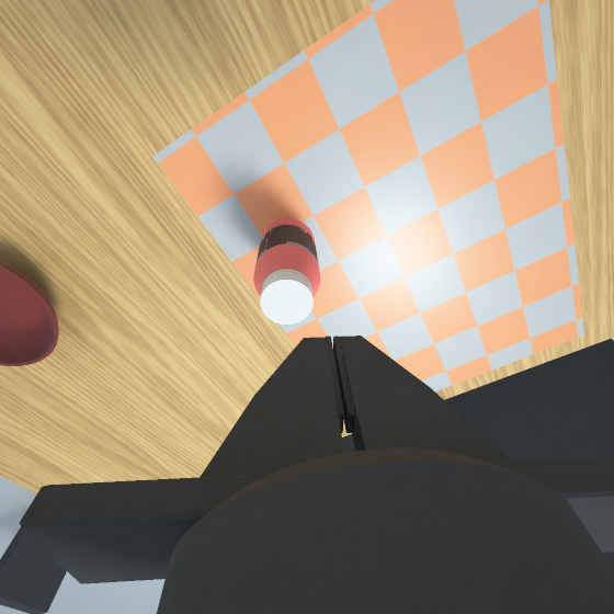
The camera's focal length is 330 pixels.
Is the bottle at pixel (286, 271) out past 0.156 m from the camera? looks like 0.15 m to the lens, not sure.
yes
